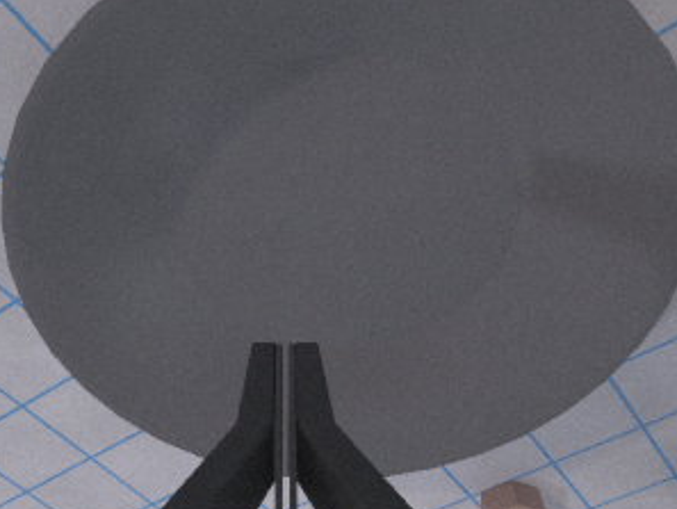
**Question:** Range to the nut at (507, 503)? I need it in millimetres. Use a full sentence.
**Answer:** The camera sees the nut at (507, 503) at a depth of 263 mm.

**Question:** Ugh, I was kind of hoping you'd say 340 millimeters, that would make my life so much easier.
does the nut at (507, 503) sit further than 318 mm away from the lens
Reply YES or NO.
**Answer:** NO

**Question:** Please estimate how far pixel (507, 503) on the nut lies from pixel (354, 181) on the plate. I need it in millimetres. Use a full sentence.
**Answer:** The Euclidean distance from pixel (507, 503) on the nut to pixel (354, 181) on the plate measures 135 mm.

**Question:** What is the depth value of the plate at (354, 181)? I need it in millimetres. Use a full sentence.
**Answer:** The camera is separated from the plate at (354, 181) by 189 mm.

